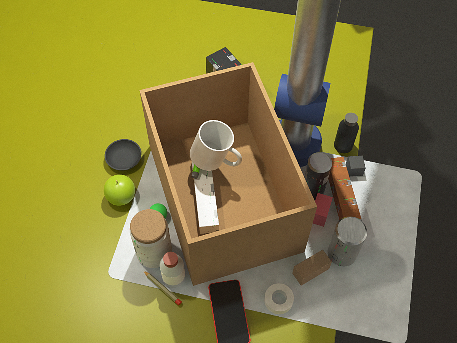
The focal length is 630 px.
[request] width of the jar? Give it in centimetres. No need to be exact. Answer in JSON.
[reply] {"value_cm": 8}
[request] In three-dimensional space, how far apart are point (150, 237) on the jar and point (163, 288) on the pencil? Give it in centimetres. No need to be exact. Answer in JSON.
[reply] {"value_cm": 14}
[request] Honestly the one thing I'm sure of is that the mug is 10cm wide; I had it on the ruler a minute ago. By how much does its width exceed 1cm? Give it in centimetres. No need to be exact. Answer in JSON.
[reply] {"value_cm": 9}
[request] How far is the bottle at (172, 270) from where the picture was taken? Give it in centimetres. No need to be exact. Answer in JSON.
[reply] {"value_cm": 133}
